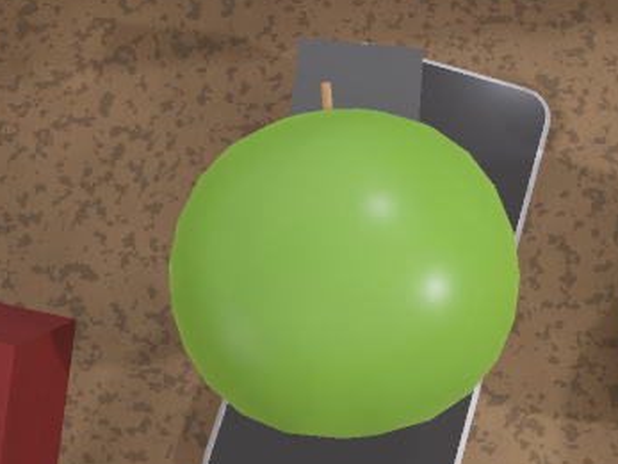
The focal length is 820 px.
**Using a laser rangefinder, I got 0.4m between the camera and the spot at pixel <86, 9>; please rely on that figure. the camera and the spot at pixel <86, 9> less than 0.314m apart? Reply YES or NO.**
NO.

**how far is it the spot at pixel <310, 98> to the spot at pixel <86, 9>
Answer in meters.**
0.147

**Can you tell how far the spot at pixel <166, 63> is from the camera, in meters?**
0.394

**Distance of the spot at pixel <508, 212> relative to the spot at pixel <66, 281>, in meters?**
0.202

